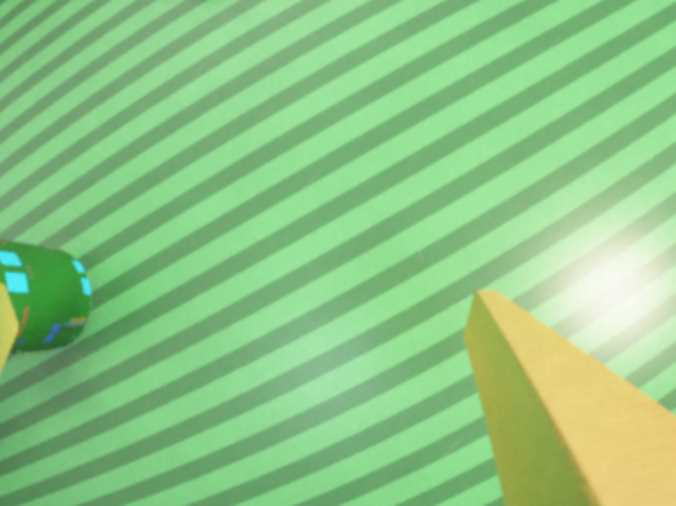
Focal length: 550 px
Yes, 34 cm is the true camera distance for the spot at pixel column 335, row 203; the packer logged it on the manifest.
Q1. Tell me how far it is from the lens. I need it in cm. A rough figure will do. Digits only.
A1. 34

